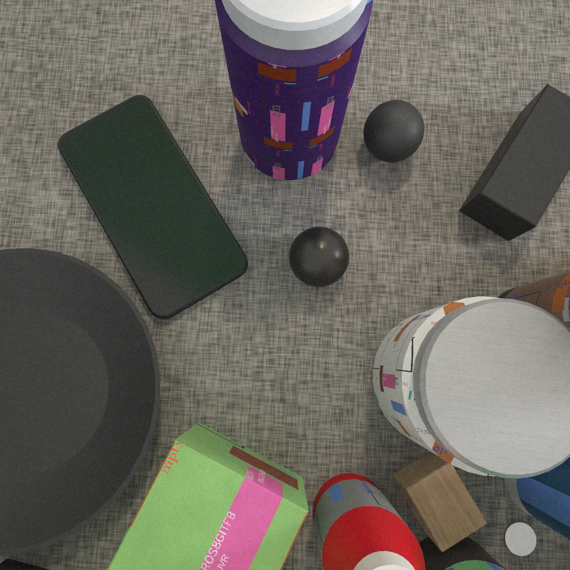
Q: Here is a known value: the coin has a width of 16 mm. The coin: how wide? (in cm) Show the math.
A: True size ≈ 1.6 cm (your figure)
Answer: 1.6 cm
